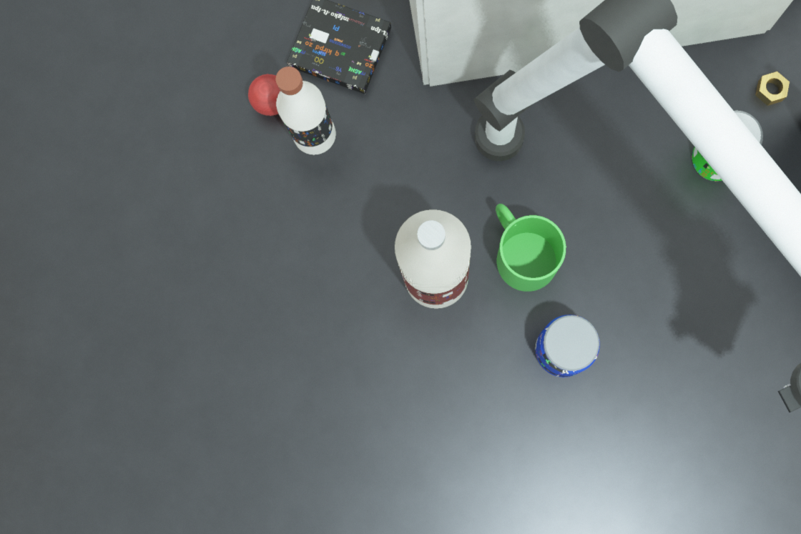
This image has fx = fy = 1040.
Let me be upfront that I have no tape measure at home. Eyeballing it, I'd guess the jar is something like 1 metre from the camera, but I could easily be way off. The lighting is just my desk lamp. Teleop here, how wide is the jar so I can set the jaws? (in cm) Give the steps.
Distance ≈ 131.9 cm
Endpoints: (544, 369), (590, 323)
Apparent span = √((590 − 544)² + (369 − 323)²) = 65 px
Real span = distance × apparent span / focal length = 131.9 × 65 / 1040 = 8.2 cm
